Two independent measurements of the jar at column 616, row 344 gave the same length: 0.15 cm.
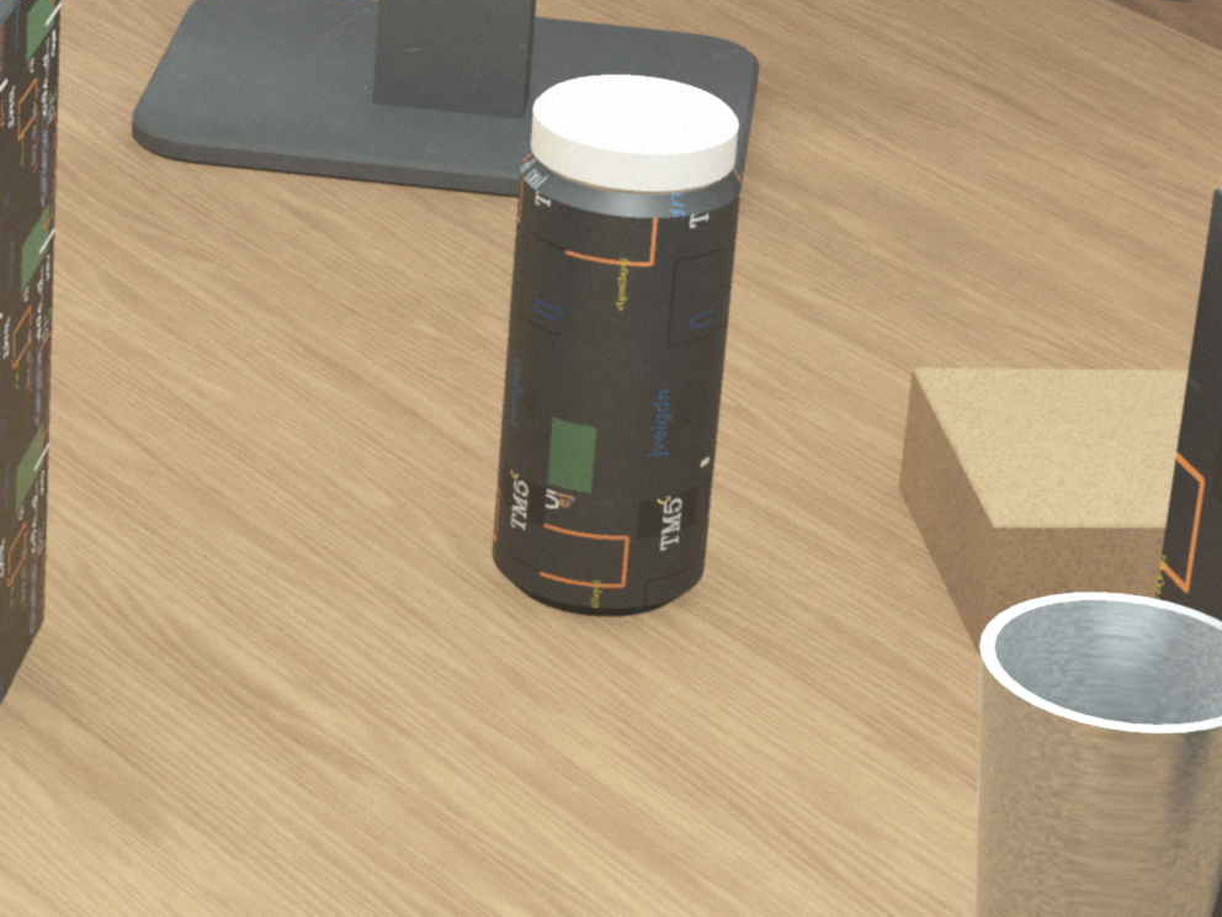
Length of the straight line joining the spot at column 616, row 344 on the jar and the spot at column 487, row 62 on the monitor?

0.39m.

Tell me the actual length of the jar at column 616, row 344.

It looks closer to 0.15m, so I'd double-check that 0.15 cm.

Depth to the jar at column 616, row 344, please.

1.22m.

